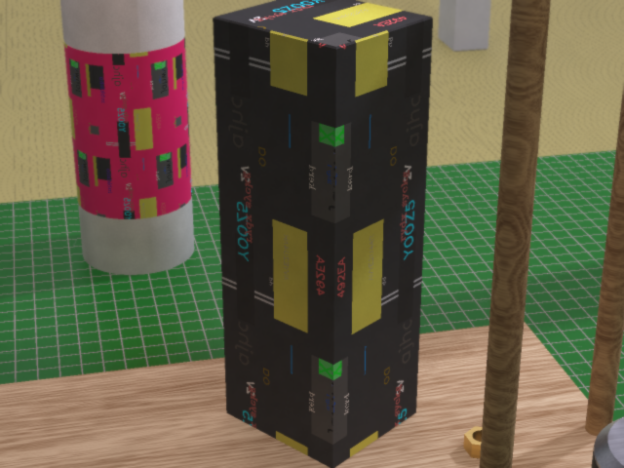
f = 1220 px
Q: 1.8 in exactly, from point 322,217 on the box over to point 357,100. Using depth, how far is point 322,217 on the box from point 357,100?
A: 1.8 in.
